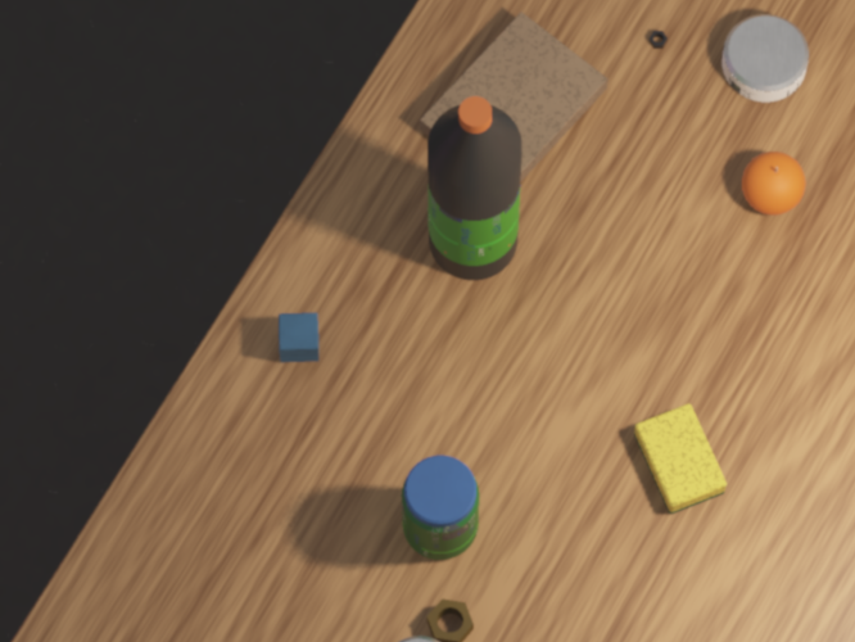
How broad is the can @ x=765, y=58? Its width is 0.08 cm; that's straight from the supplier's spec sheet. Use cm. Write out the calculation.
0.08 cm can't be right, so I'll go by the picture.
Distance from the camera ≈ 365.3 cm
Edge pixels: (723, 58), (808, 58)
Span in the image = 808 - 723 = 85 px
Focal length ≈ 3650 px
Real span = distance from the camera × span in the image / focal length = 365.3 × 85 / 3650 = 8.5 cm
